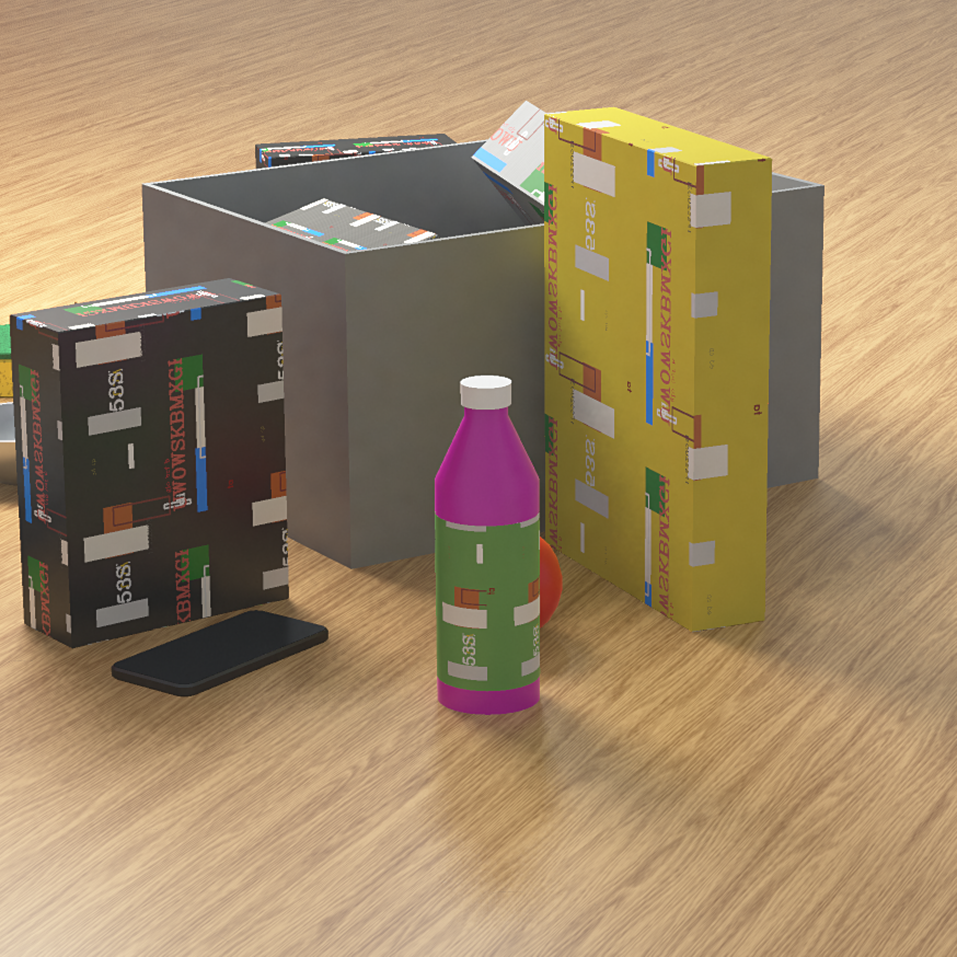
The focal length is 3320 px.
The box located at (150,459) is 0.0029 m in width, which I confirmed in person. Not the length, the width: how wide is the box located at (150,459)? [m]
Roughly 0.18 m. The 0.0029 m figure must have the wrong number or unit.
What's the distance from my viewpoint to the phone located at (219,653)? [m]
About 2.08 m
